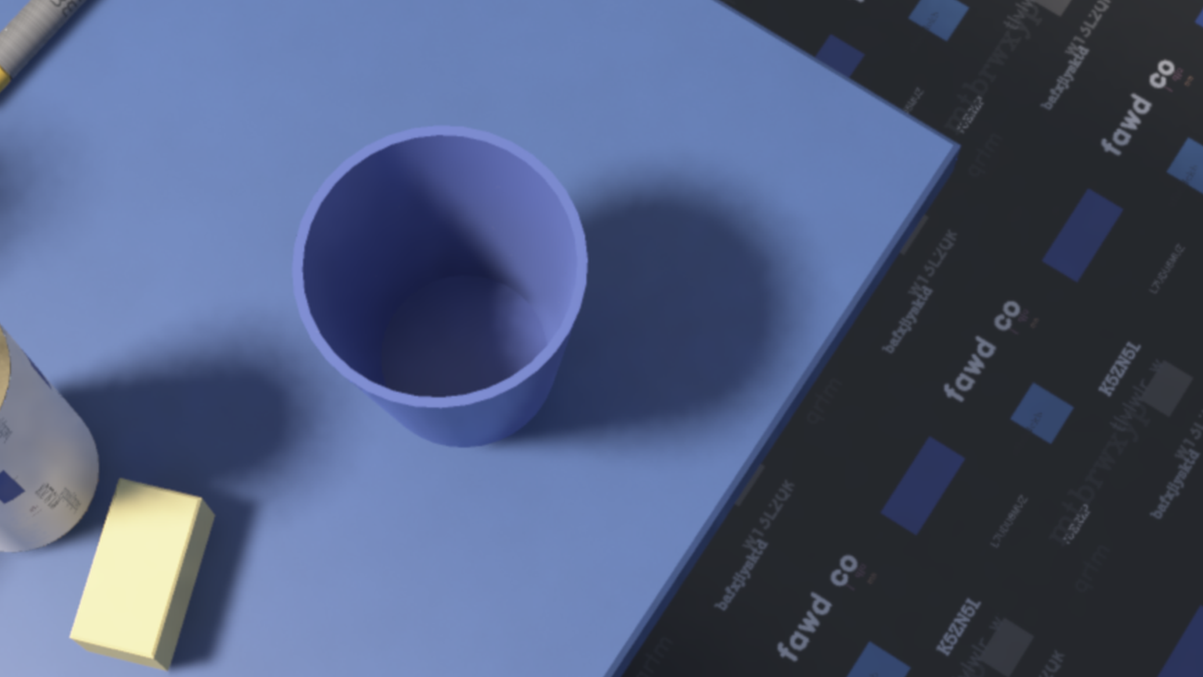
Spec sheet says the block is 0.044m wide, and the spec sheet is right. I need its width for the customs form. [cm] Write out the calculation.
Real size: about 4.4 cm (your figure)
So the width is 4.4 cm.
